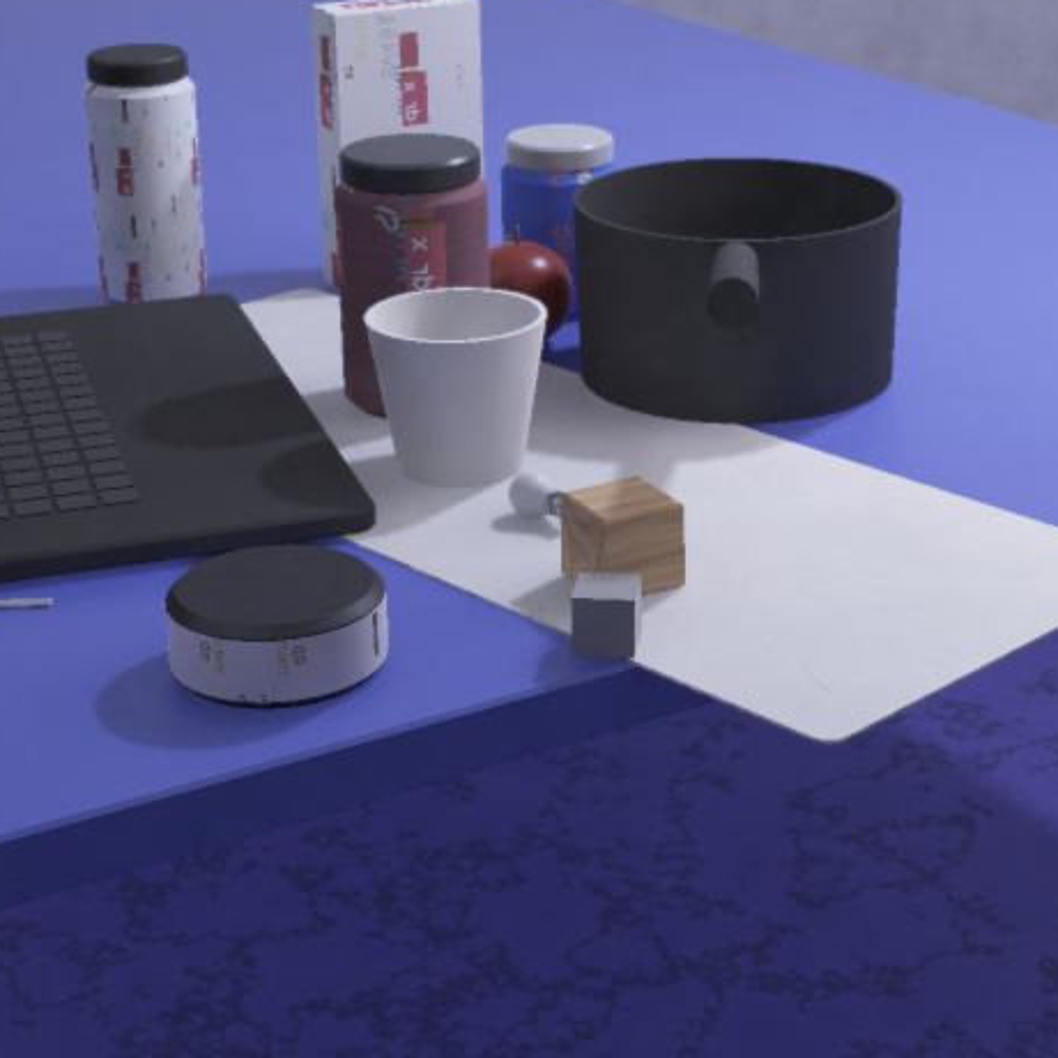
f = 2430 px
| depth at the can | 91 cm |
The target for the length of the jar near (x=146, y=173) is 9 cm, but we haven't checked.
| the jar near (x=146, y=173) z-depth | 137 cm |
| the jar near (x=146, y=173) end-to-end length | 14 cm |
